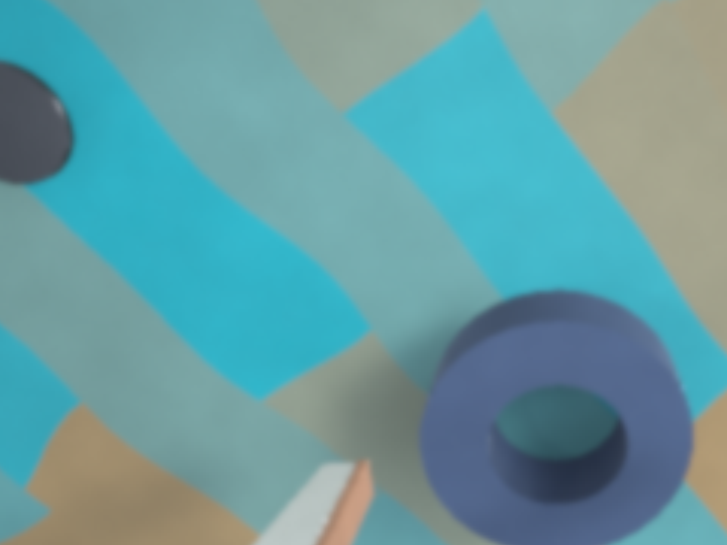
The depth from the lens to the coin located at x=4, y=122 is 0.18 meters.
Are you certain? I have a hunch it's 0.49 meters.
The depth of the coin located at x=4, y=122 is 0.18 meters.
